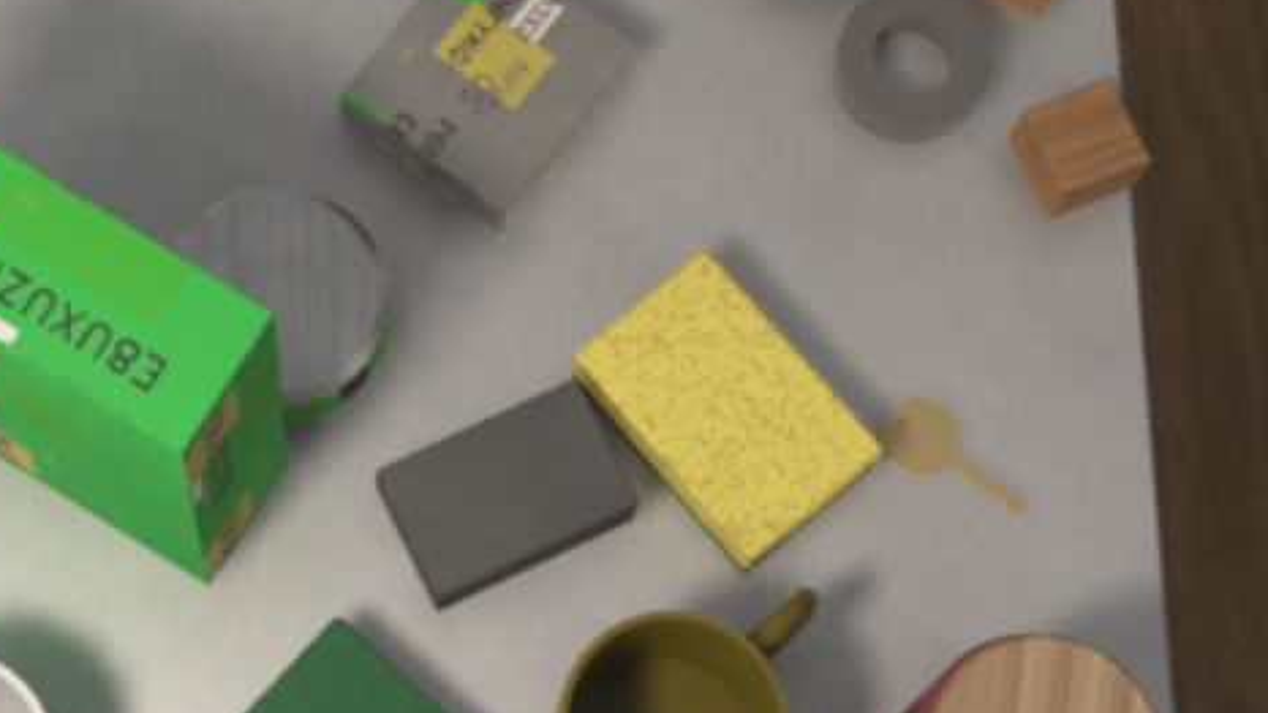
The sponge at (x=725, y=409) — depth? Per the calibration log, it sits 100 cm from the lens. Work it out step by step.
Depth = 100.0 cm (given)
So the depth is 100.0 cm.
